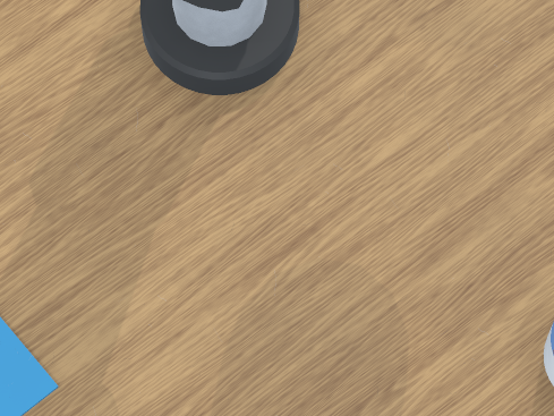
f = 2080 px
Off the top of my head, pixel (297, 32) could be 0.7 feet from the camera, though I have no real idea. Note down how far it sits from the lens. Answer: About 5.1 feet.
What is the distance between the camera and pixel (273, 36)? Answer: Pixel (273, 36) sits about 5 feet away.
